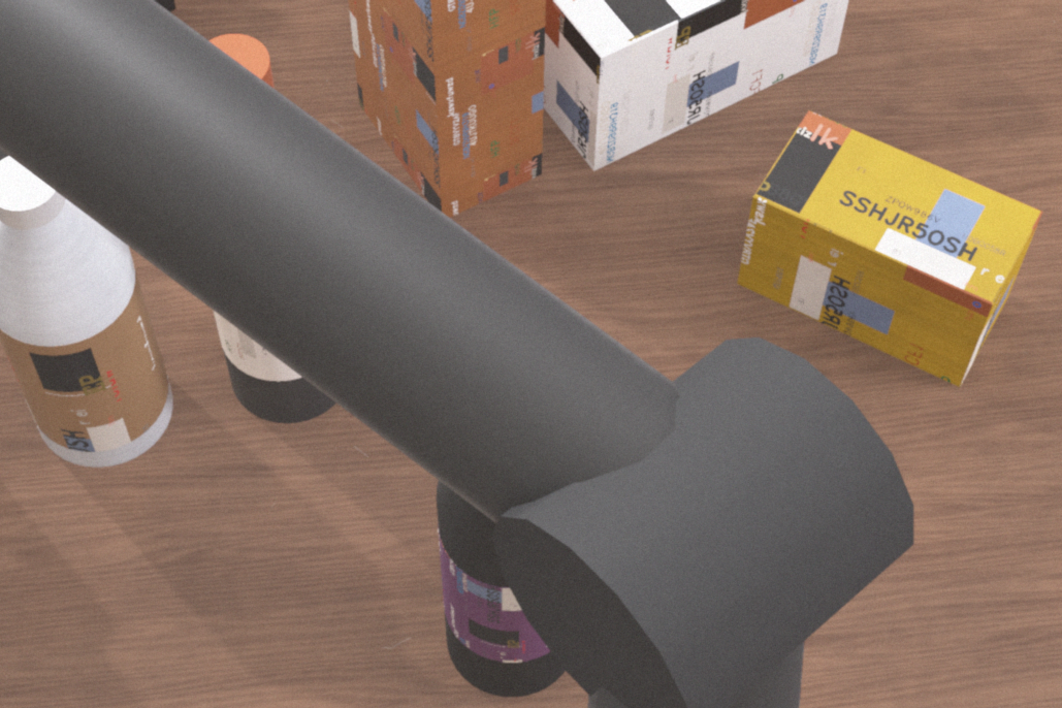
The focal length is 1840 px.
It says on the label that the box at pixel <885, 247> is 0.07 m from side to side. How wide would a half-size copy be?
0.035 m
